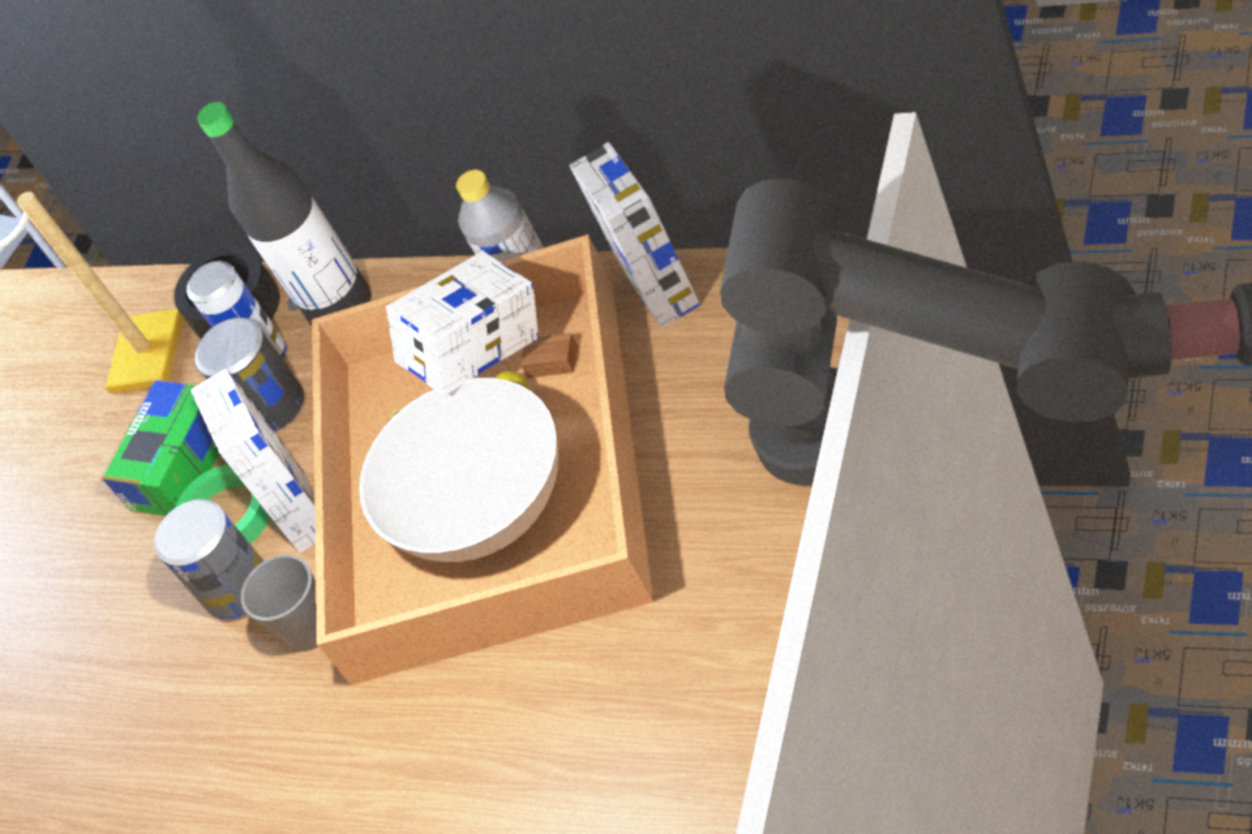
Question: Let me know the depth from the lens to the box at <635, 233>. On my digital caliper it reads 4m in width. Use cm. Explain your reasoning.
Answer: 4m can't be right, so I'll go by the picture.
Real span ~ 5.1 cm
Edge pixels: (612, 246), (660, 222)
Span in the image = sqrt((660 - 612)**2 + (246 - 222)**2) = 54 px
Focal length ~ 2300 px
Depth = focal length * real span / span in the image = 2300 * 5.1 / 54 = 217.2 cm
